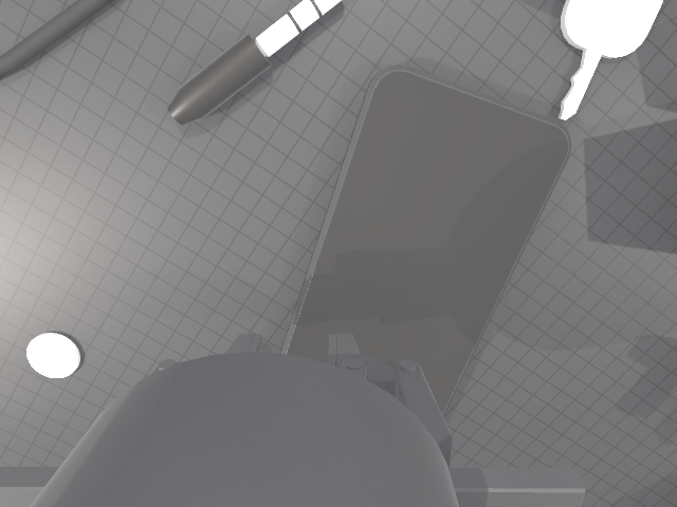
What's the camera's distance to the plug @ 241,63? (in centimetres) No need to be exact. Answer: 13
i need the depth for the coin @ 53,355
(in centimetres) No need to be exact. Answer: 17
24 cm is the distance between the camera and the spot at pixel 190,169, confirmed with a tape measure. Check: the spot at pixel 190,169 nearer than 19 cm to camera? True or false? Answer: False.
